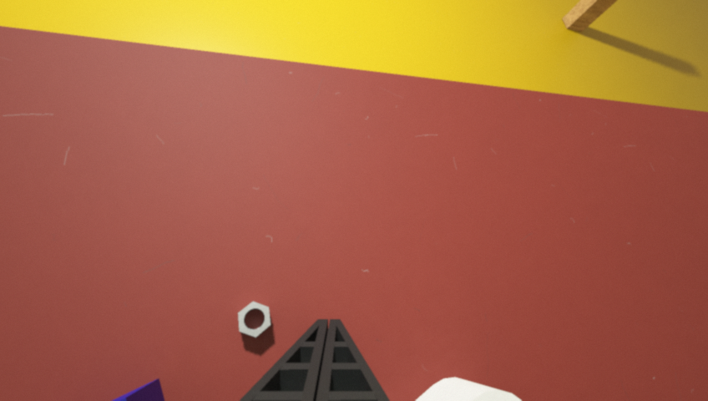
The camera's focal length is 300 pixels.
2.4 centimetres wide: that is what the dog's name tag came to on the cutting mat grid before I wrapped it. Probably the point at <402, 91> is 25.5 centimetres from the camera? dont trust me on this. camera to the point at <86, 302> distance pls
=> 12.1 centimetres
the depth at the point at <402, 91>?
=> 21.5 centimetres
